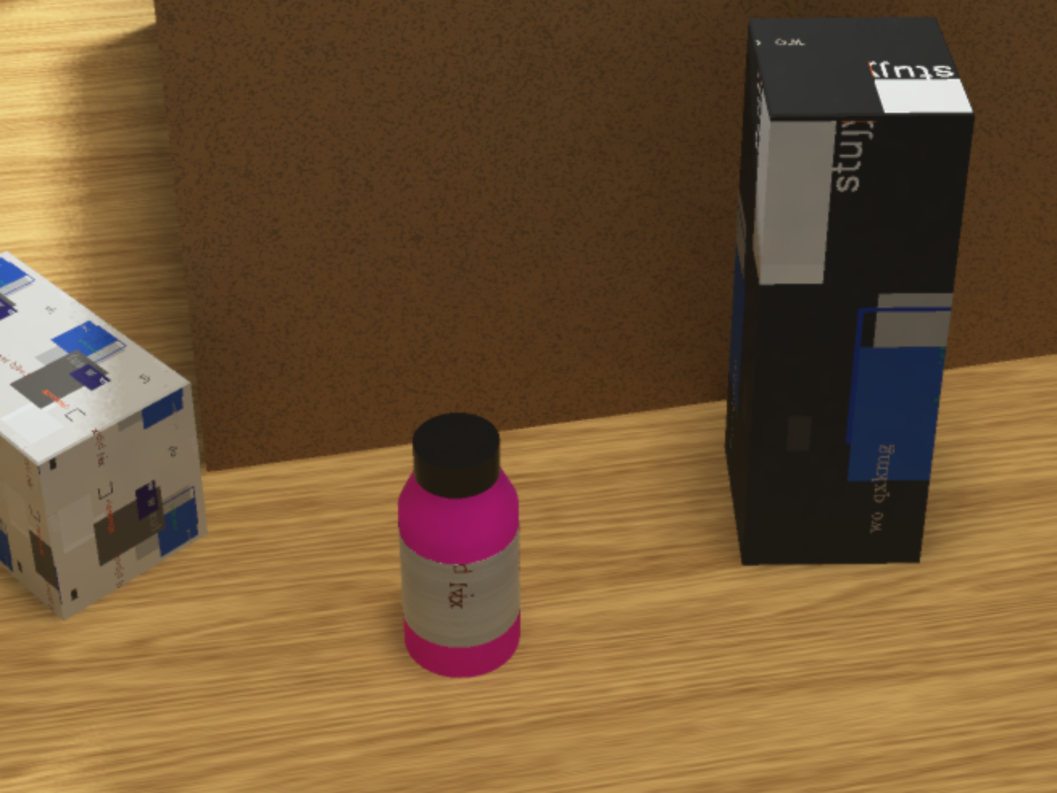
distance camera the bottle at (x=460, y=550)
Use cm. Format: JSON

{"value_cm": 68.5}

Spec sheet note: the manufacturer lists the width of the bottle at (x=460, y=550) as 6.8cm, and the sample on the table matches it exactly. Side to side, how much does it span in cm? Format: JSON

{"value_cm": 6.8}

